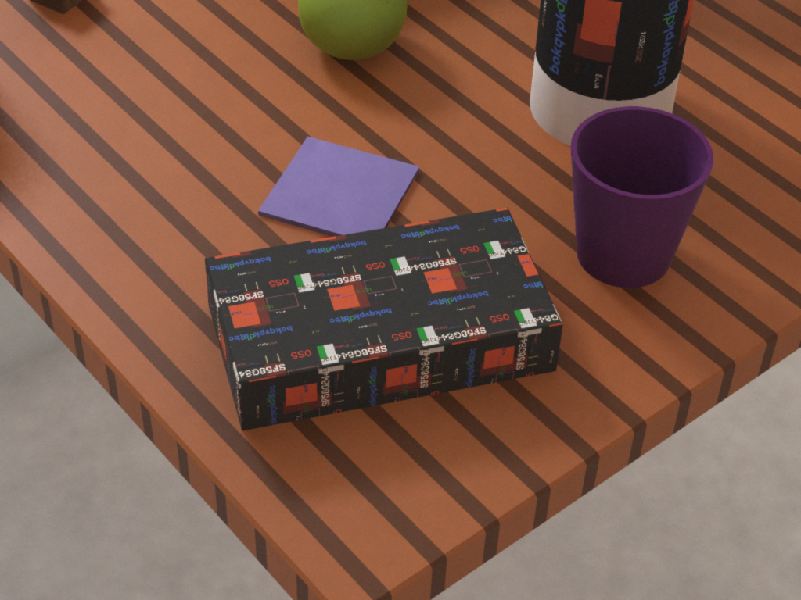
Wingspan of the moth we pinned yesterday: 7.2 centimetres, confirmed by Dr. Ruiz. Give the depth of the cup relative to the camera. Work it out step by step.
Actual size ≈ 6.6 cm
Endpoints: (573, 197), (699, 197)
Size in the image = 699 - 573 = 126 px
Focal length ≈ 1590 px
Depth = focal length × actual size / size in the image = 1590 × 6.6 / 126 = 83.3 cm
